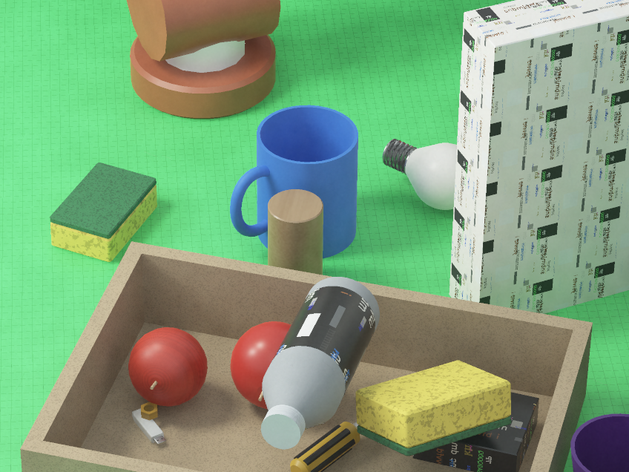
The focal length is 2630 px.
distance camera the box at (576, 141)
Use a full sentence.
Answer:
Seen from the camera, the box at (576, 141) lies at a depth of 6.8 ft.
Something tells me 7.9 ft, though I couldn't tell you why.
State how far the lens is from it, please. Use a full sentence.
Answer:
The camera is separated from the box at (576, 141) by 6.8 ft.
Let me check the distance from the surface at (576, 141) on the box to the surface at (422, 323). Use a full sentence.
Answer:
The surface at (576, 141) on the box and the surface at (422, 323) are 0.6 ft apart.
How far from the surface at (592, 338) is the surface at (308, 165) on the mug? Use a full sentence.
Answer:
A straight line from the surface at (308, 165) on the mug to the surface at (592, 338) would be 0.9 ft long.
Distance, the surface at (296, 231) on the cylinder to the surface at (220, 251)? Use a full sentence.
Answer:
Between the surface at (296, 231) on the cylinder and the surface at (220, 251), the distance is 0.4 ft.
